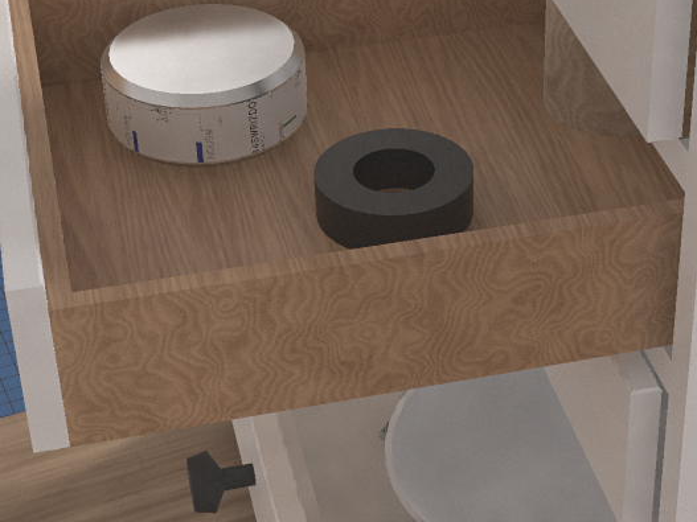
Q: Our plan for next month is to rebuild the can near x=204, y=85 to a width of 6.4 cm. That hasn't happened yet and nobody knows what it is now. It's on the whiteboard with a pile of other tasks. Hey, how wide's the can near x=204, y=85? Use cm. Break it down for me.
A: Distance from the camera ~ 75.1 cm
Edge pixels: (105, 93), (304, 77)
Span in the image = sqrt((304 - 105)**2 + (93 - 77)**2) = 200 px
Focal length ~ 1820 px
Real span = distance from the camera * span in the image / focal length = 75.1 * 200 / 1820 = 8.3 cm
